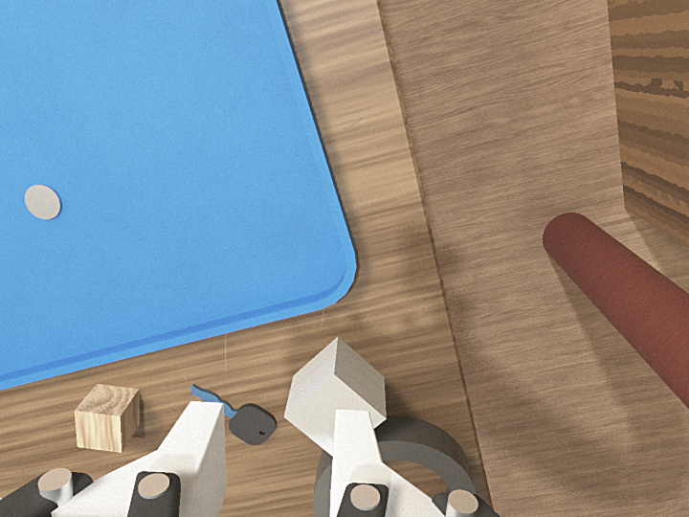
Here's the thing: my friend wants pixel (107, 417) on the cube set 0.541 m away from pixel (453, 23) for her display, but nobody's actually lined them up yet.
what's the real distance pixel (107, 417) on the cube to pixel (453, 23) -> 0.752 m
